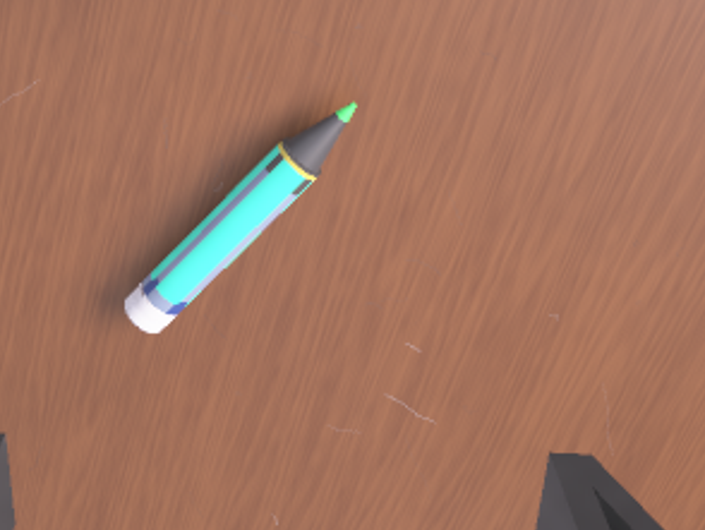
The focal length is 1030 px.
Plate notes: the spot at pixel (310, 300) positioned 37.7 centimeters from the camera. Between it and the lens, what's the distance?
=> 37.7 centimeters.
